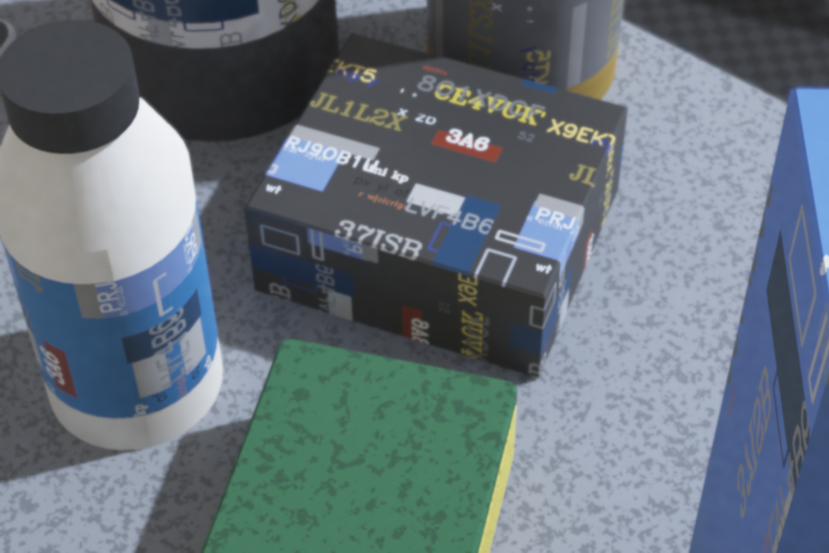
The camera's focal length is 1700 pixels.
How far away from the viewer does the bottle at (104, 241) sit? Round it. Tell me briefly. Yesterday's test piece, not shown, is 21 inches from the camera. Estimated at 15 inches.
